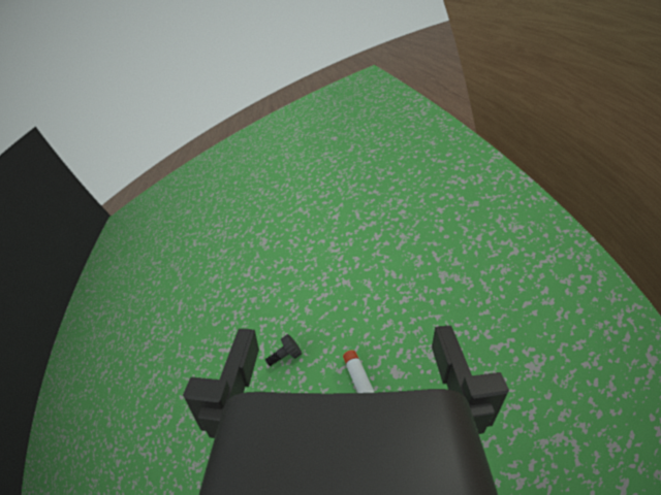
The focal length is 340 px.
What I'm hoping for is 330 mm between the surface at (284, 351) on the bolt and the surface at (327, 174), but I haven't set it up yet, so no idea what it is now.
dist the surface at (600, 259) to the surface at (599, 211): 443 mm
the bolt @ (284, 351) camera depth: 307 mm
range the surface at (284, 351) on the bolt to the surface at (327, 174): 298 mm
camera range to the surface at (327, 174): 514 mm
